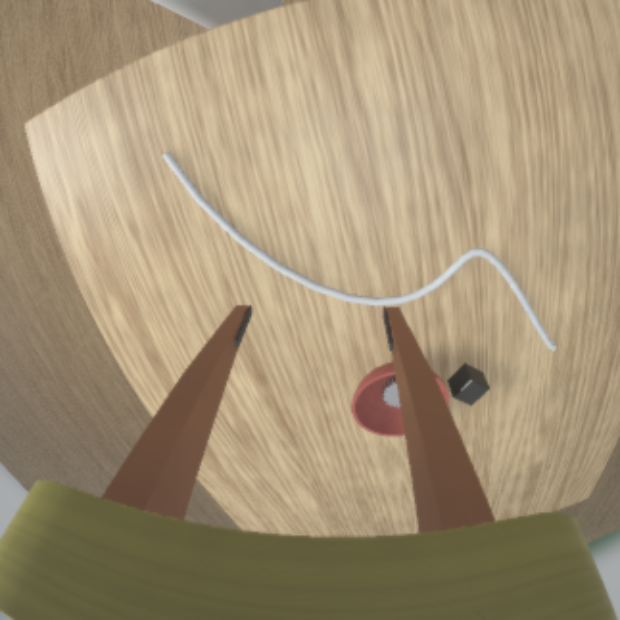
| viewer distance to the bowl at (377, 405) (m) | 0.336 |
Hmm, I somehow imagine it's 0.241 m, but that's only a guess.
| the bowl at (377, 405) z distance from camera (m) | 0.336 |
